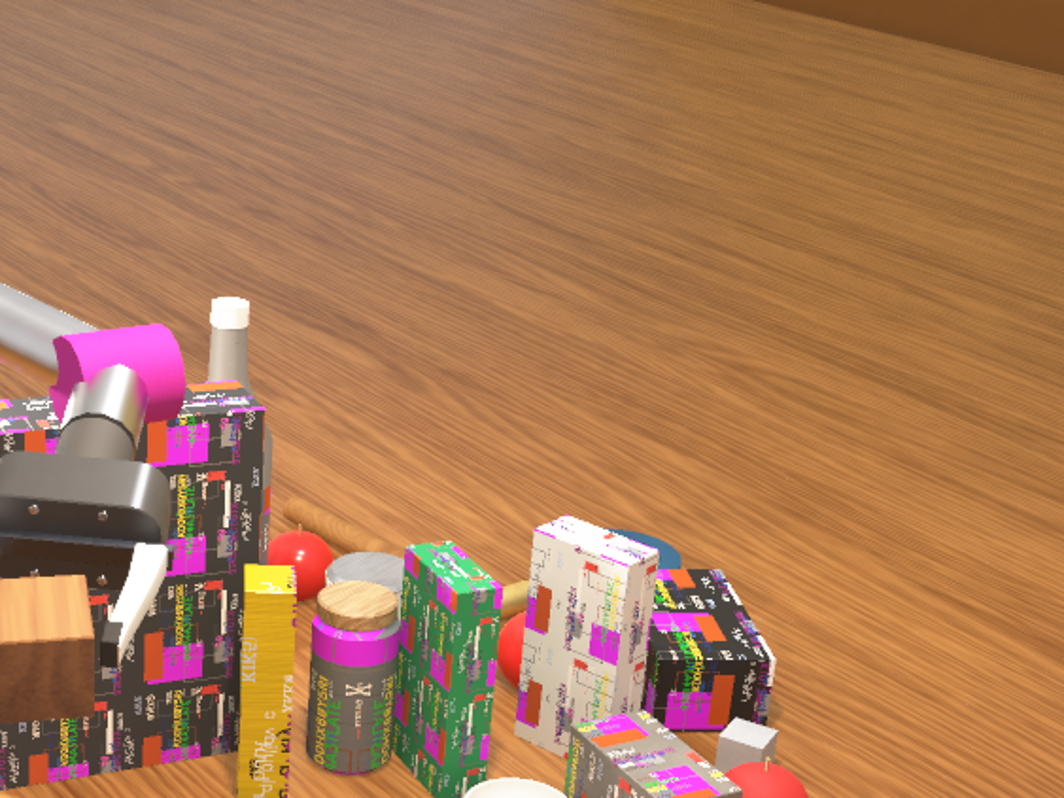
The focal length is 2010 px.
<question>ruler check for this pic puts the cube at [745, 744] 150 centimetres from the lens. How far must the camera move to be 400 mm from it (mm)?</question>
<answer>1100</answer>
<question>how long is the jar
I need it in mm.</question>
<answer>143</answer>
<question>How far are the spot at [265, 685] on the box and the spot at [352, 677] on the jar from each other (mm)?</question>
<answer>78</answer>
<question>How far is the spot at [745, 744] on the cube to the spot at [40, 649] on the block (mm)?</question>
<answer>751</answer>
